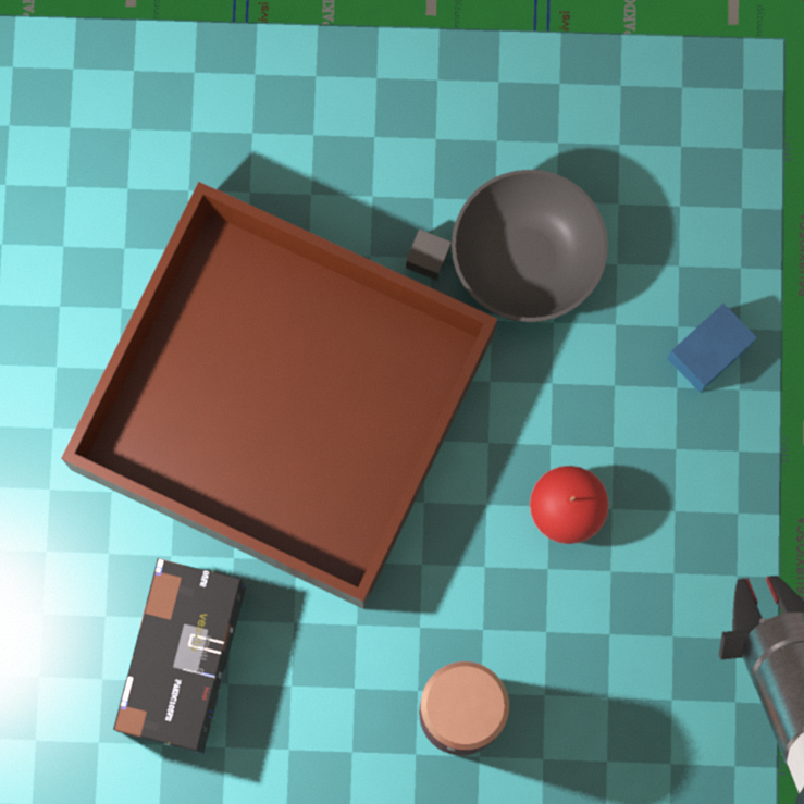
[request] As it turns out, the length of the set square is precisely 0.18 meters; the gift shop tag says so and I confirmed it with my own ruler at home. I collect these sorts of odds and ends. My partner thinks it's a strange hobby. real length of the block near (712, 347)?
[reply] 0.06 meters
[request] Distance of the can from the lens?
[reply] 1.91 meters
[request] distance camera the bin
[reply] 2.08 meters
